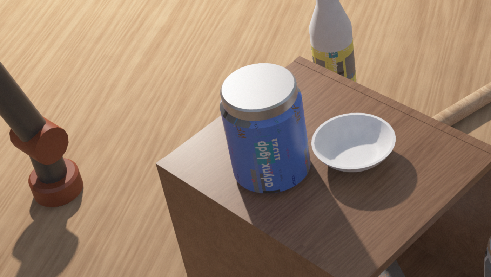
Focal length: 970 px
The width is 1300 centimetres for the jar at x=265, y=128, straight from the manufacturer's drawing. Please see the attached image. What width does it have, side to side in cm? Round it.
It looks closer to 8 centimetres, so I'd double-check that 1300 centimetres.
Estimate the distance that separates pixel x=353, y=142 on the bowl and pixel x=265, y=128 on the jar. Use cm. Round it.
14 centimetres
